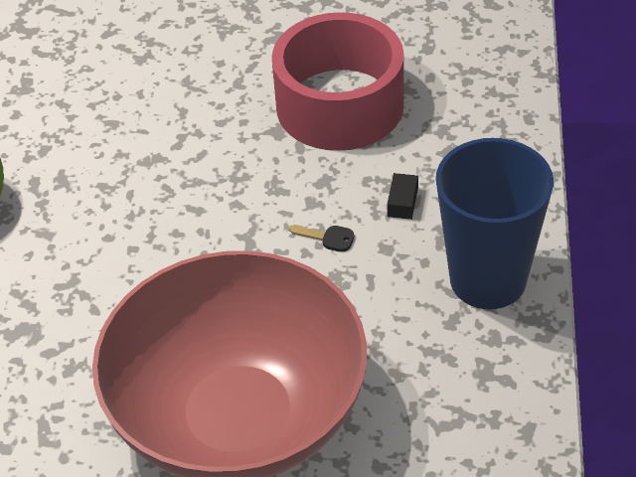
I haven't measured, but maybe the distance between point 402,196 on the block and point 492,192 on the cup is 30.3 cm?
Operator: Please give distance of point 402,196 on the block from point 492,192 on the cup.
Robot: Measured in 3D, the distance from point 402,196 on the block to point 492,192 on the cup is 7.7 cm.
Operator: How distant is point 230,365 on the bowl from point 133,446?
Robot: As the crow flies, point 230,365 on the bowl to point 133,446 is 11.3 cm.
